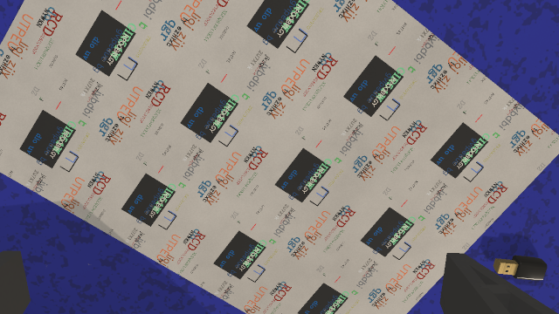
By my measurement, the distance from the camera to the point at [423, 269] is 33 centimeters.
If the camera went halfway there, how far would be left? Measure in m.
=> 0.165
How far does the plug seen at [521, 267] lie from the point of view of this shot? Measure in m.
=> 0.32
